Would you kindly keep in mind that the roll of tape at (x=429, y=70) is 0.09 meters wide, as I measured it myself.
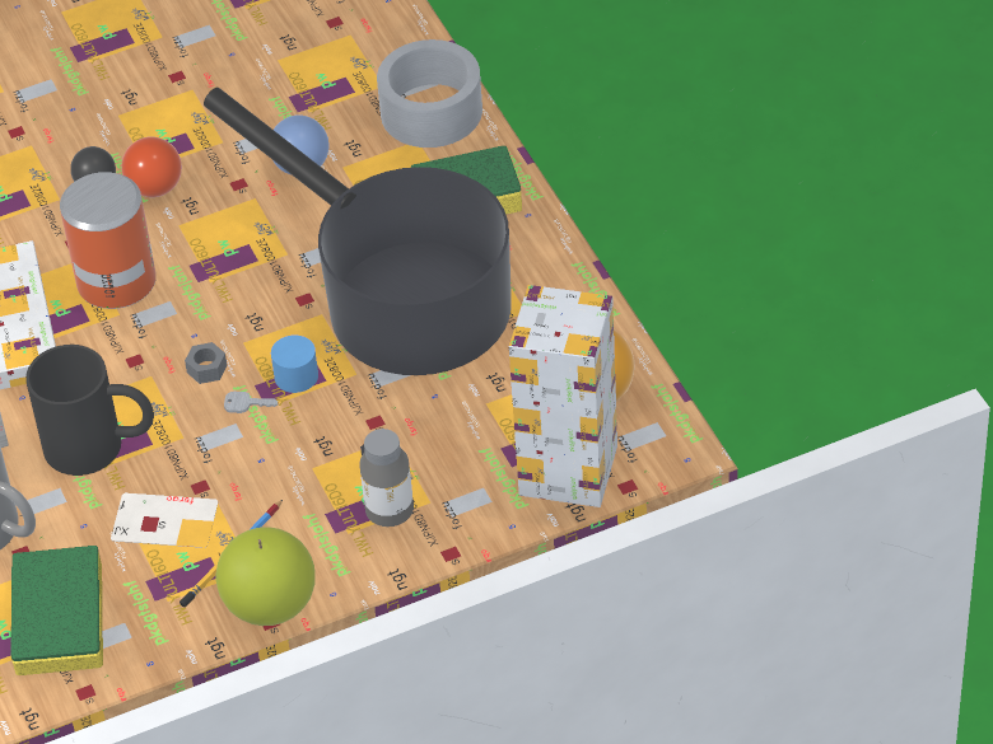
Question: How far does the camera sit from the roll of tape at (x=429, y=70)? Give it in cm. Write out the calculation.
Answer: Physical size = 9.0 cm, as given
Edge pixels: (379, 98), (480, 89)
Size in pixels = √((480 - 379)² + (98 - 89)²) = 101 px
Focal length ≈ 3300 px
Distance from the camera = focal length · physical size / size in pixels = 3300 · 9.0 / 101 = 294.1 cm
